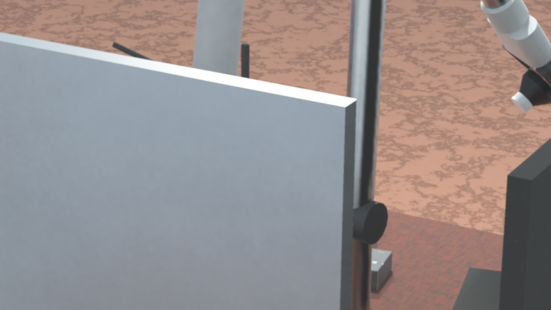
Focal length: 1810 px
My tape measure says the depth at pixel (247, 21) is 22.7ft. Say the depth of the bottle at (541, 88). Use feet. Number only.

9.4

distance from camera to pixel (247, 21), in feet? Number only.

22.7

